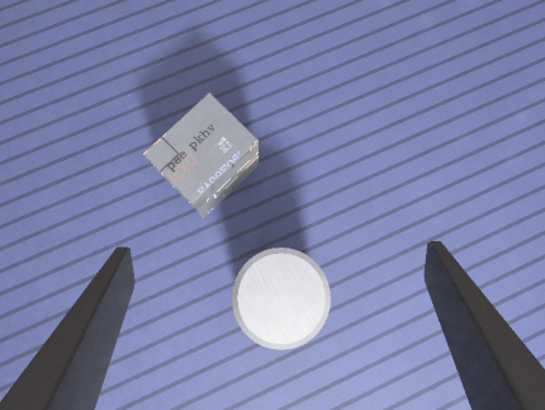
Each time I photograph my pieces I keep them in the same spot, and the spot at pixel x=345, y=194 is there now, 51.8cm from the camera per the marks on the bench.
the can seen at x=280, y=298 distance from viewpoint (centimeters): 37.7
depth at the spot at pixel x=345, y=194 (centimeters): 51.8
